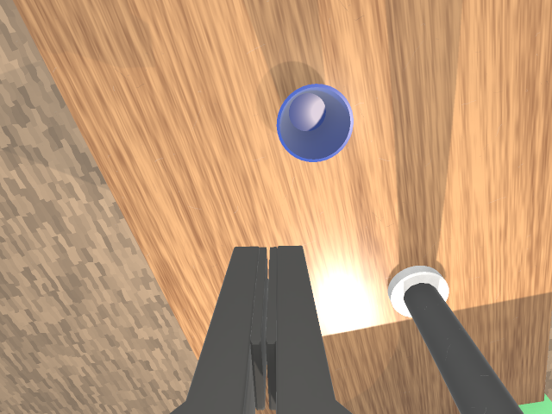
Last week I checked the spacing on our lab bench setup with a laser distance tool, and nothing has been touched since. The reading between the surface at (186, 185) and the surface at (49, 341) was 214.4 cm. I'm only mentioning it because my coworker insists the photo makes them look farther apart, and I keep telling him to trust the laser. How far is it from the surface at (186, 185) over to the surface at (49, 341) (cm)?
214.4 cm

